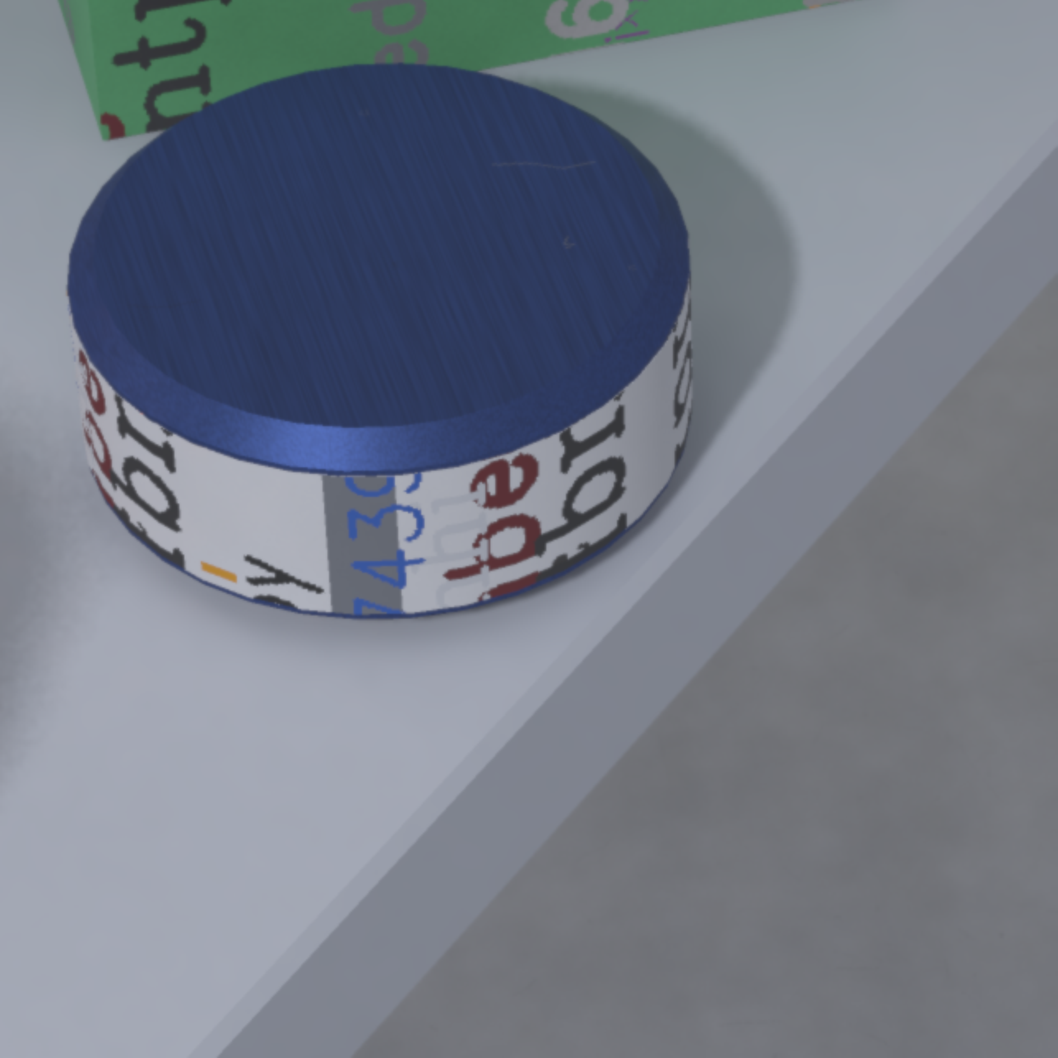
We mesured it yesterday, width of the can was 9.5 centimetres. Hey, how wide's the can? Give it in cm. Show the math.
Physical size = 9.5 cm (your figure)
There's nothing to calculate: the width is 9.5 cm.
